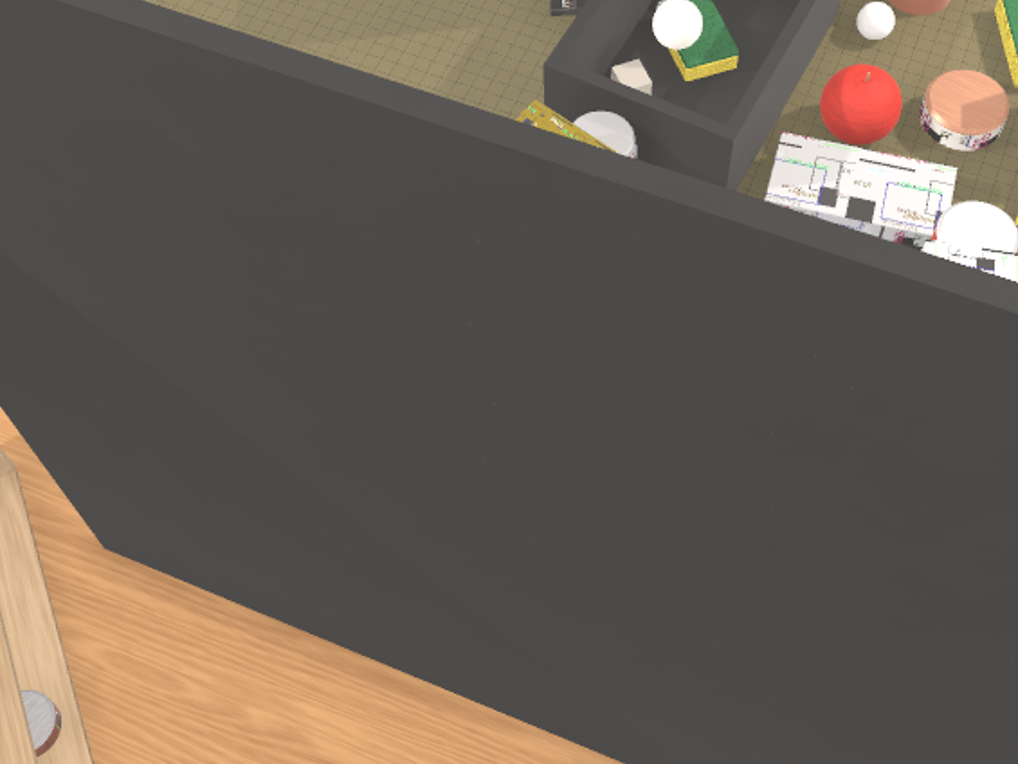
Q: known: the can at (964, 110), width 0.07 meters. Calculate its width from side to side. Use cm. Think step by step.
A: Physical span = 7.0 cm (given)
There's nothing to calculate: the width is 7.0 cm.
